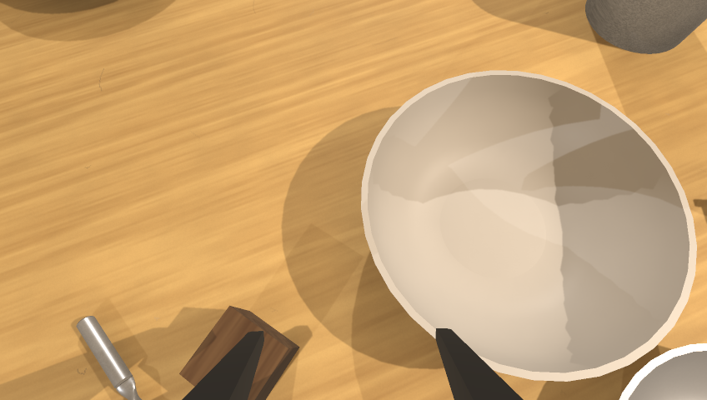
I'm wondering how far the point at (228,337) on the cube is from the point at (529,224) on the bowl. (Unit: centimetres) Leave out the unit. 16.7
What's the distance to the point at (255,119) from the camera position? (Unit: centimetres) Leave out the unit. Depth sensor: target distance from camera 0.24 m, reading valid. 24
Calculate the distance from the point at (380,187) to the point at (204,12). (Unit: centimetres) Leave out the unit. 20.8
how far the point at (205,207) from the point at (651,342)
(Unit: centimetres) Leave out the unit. 23
